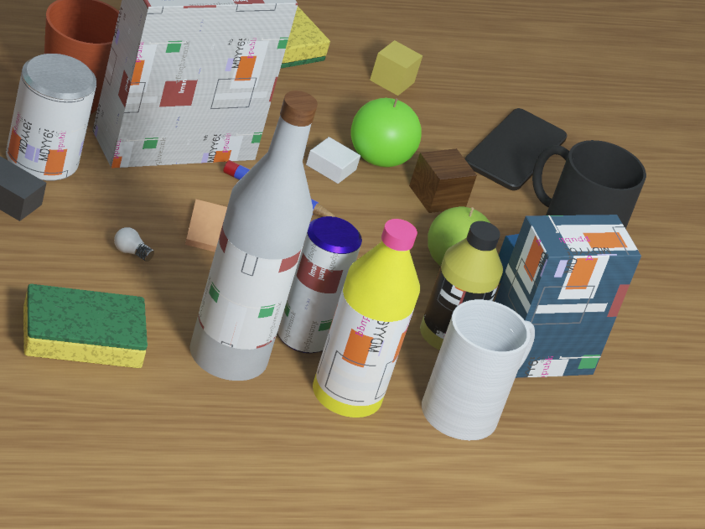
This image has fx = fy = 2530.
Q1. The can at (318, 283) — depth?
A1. 2.38 meters

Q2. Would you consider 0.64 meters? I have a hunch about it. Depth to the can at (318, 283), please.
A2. 2.38 meters

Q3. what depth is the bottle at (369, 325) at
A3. 2.31 meters

